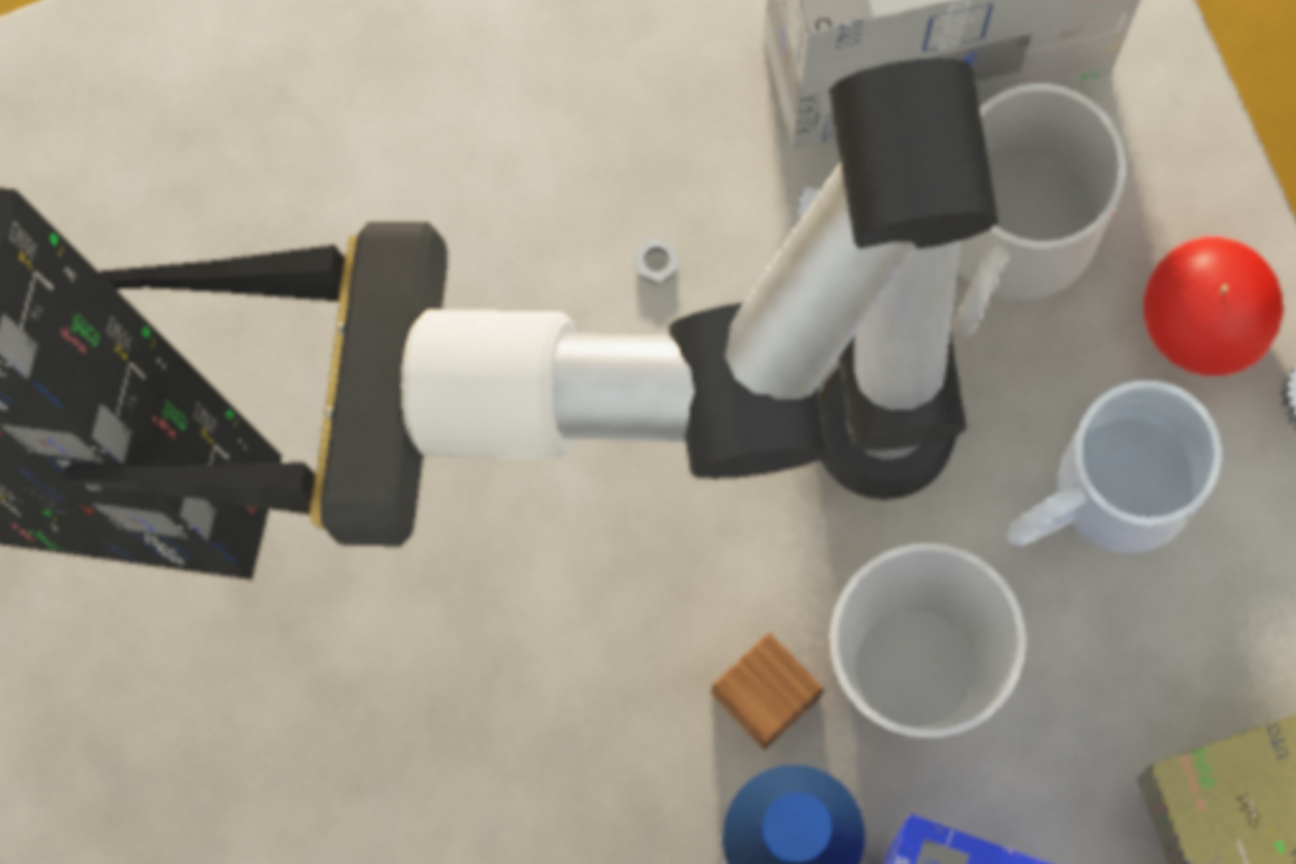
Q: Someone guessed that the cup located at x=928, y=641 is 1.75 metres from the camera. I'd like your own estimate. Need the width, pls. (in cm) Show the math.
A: Distance from the camera ~ 194.5 cm
Endpoints: (832, 640), (1022, 640)
Size in pixels = 1022 - 832 = 190 px
Focal length ~ 4250 px
Actual size = distance from the camera * size in pixels / focal length = 194.5 * 190 / 4250 = 8.7 cm
